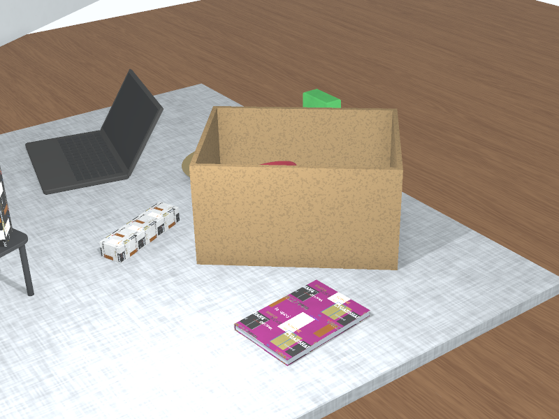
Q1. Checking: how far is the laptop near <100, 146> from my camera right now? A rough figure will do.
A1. 219 cm

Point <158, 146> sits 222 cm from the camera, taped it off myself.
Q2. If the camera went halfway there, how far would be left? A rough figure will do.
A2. 111 cm

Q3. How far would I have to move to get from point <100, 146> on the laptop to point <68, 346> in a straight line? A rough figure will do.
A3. 82 cm

